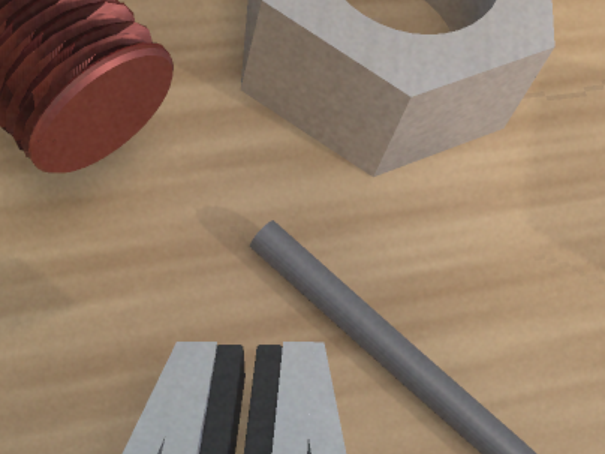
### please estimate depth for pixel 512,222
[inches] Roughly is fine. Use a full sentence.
The range from the camera to pixel 512,222 is 5 in.

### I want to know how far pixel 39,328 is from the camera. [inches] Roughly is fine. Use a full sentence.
Pixel 39,328 has a depth from the camera of 5 in.

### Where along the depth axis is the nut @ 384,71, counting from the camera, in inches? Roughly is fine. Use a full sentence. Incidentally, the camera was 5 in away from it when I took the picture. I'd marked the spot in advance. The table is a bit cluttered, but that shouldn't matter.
The depth of the nut @ 384,71 is 5 in.

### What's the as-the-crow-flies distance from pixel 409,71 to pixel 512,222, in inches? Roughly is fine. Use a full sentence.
The vector from pixel 409,71 to pixel 512,222 has a length of 1 in.

